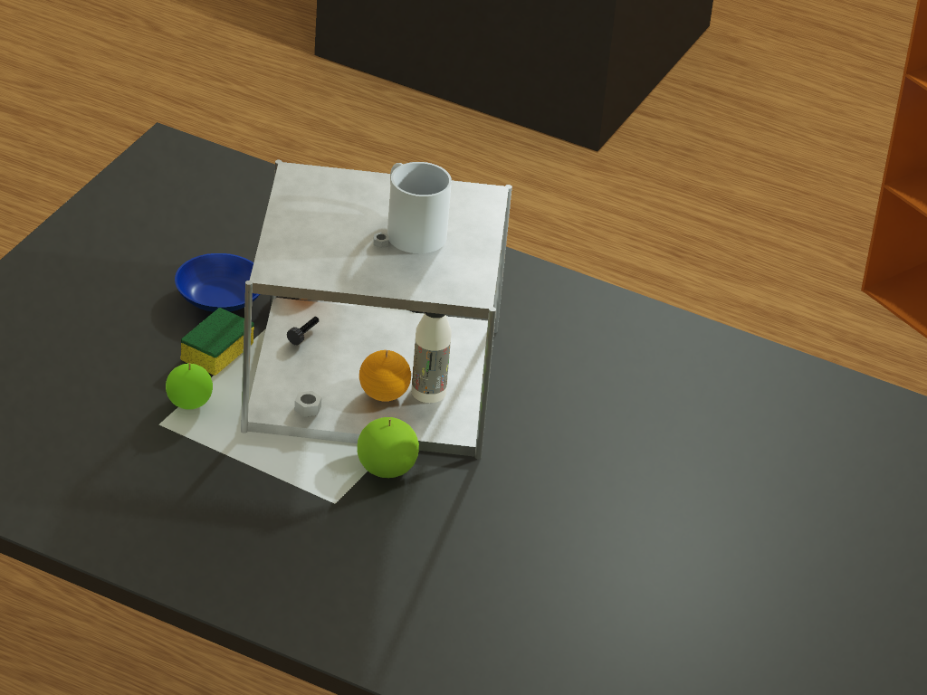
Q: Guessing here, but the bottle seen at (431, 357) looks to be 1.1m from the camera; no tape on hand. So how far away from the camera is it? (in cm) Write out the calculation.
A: True span ≈ 4.7 cm
Opposite edges: (413, 356), (448, 359)
Span in pixels = √((448 - 413)² + (359 - 356)²) = 35 px
Focal length ≈ 2890 px
Distance = focal length · true span / span in pixels = 2890 · 4.7 / 35 = 388.1 cm
